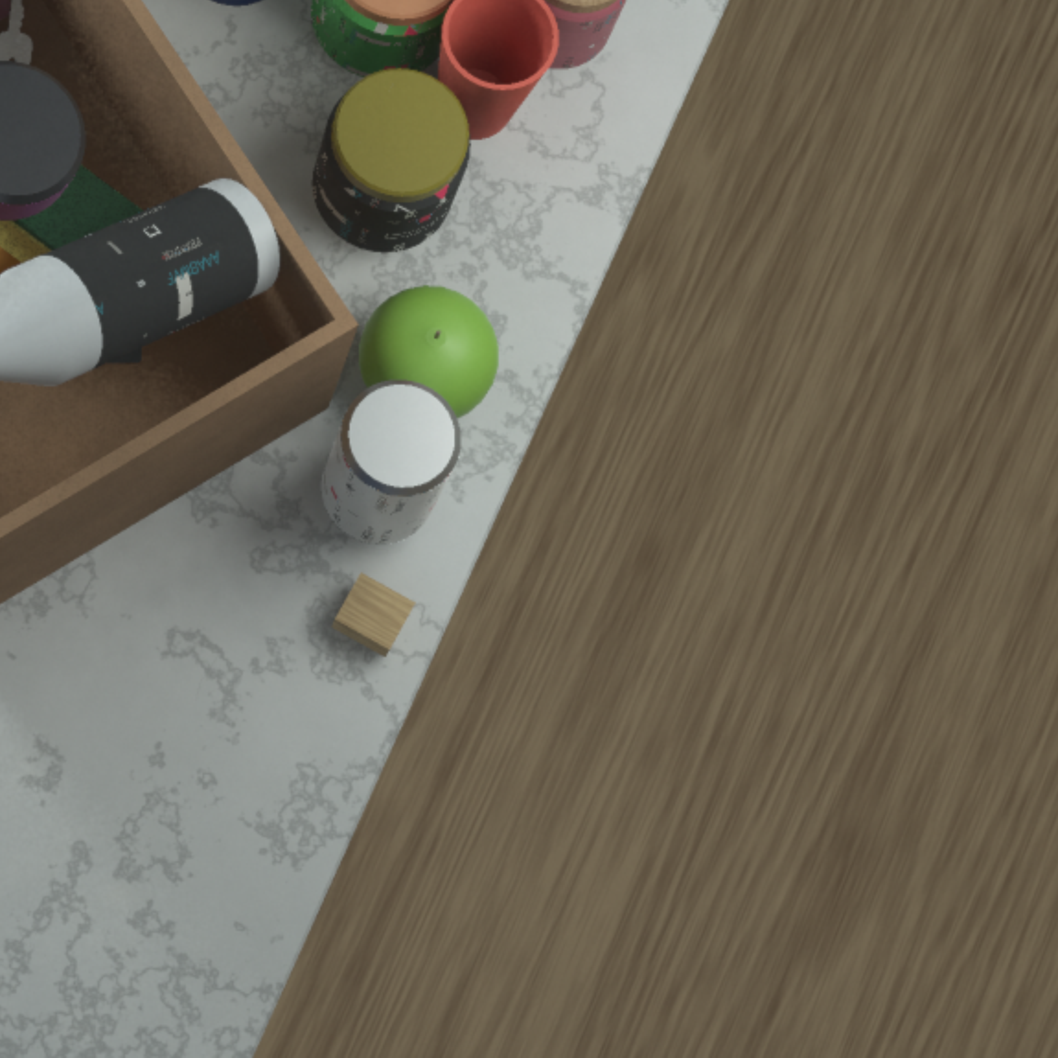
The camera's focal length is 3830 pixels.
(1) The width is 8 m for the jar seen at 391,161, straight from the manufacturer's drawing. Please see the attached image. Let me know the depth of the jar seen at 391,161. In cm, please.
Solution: about 216 cm
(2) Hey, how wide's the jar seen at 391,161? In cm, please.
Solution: Roughly 8 cm. The 8 m figure must have the wrong number or unit.
